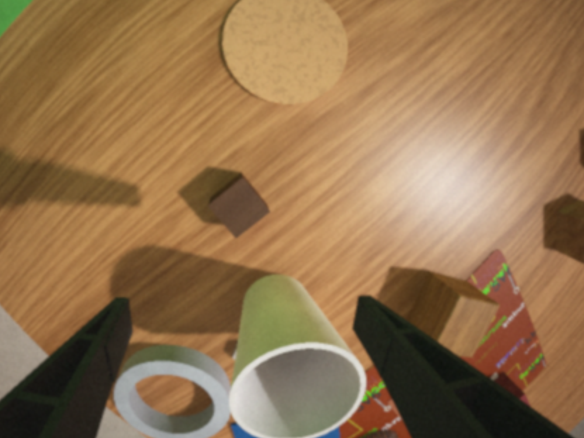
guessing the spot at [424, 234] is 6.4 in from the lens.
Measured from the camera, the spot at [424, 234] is 11.3 in away.
